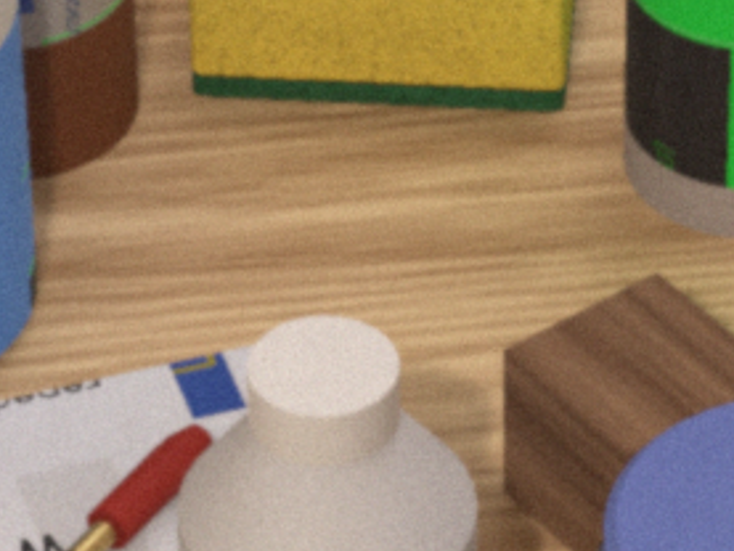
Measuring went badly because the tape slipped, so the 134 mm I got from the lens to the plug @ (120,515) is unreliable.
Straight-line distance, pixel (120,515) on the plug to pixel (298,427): 149 mm.
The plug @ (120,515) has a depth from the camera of 1206 mm.
